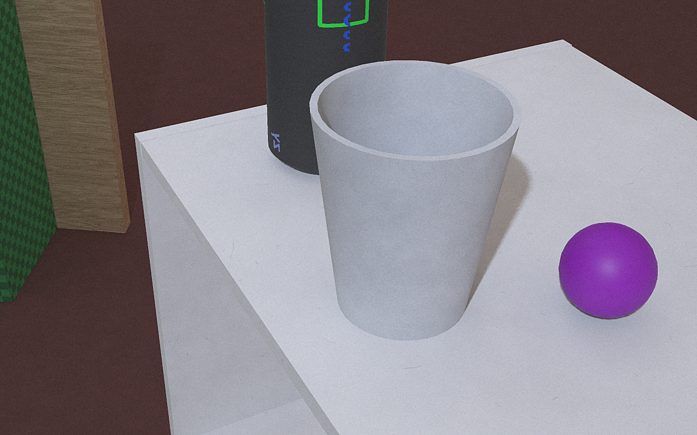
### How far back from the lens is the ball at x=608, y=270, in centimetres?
37 centimetres.

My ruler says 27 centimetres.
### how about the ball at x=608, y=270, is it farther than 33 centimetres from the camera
No.

